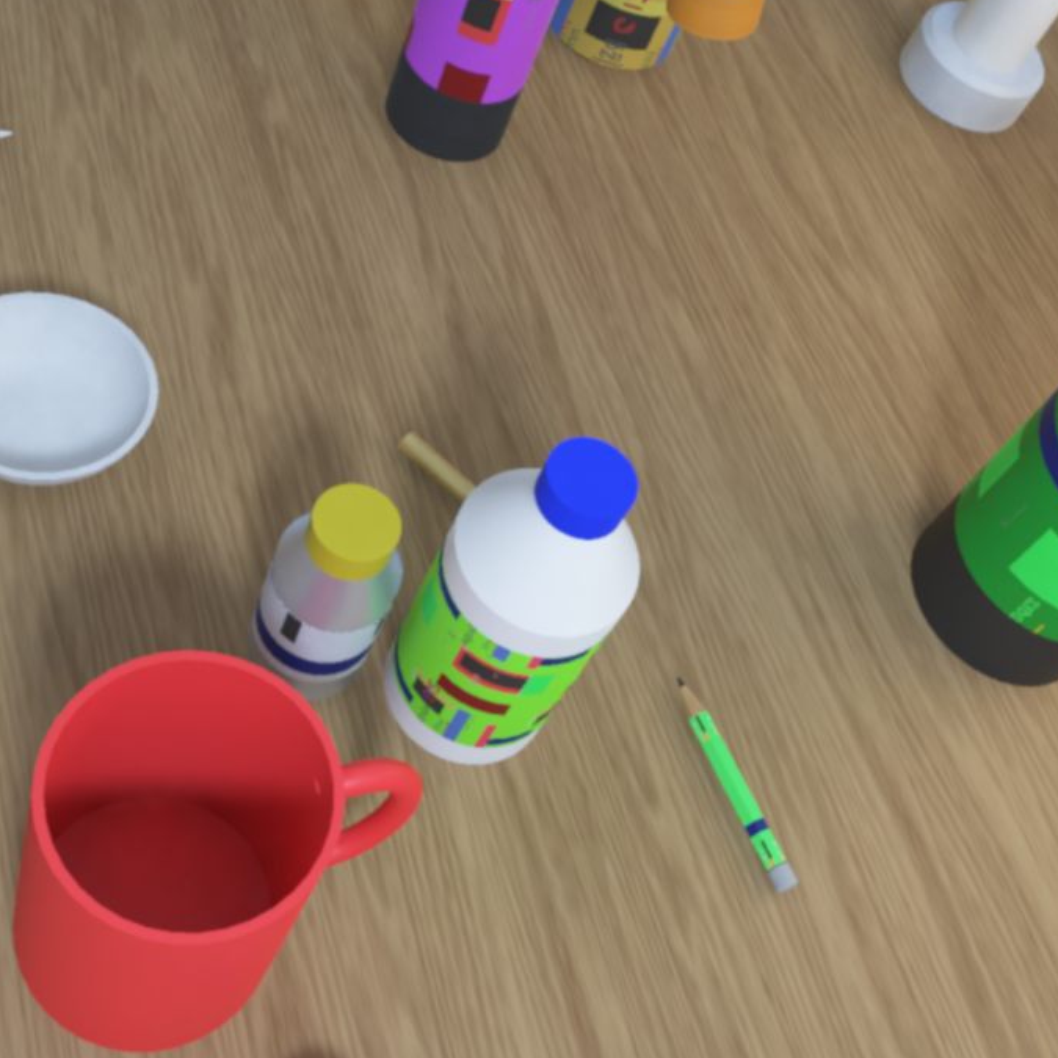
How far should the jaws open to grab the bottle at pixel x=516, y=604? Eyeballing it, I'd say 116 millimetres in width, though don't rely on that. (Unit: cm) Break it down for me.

Distance: about 52.4 cm
Opposite edges: (438, 556), (602, 640)
Size in pixels = sqrt((602 - 438)^2 + (640 - 556)^2) = 184 px
Focal length: about 1600 px
Physical size = distance * size in pixels / focal length = 52.4 * 184 / 1600 = 6.0 cm
